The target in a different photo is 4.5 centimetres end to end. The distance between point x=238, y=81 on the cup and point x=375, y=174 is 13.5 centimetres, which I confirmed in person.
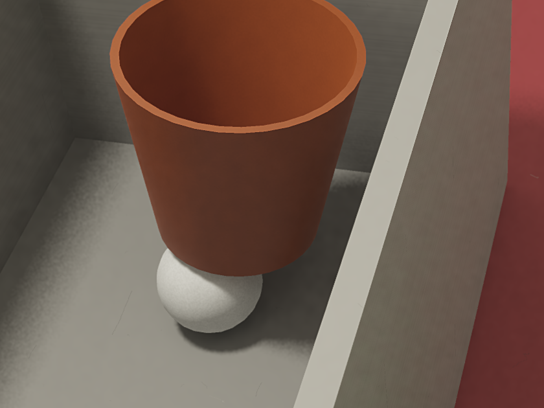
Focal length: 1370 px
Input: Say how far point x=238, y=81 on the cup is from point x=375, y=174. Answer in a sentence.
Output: The Euclidean distance from point x=238, y=81 on the cup to point x=375, y=174 measures 13.5 centimetres.
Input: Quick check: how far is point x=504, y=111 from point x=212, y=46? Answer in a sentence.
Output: Measured in 3D, the distance from point x=504, y=111 to point x=212, y=46 is 8.6 centimetres.
